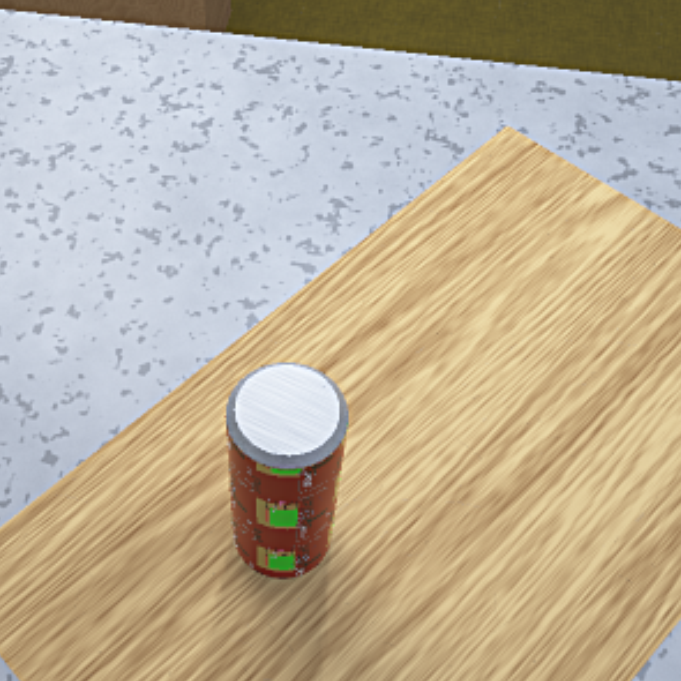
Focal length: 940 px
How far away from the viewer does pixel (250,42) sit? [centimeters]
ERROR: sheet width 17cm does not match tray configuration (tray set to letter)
roughly 75.3 cm
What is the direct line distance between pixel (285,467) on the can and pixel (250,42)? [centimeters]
roughly 46.7 cm
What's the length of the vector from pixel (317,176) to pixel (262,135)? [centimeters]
roughly 5.8 cm
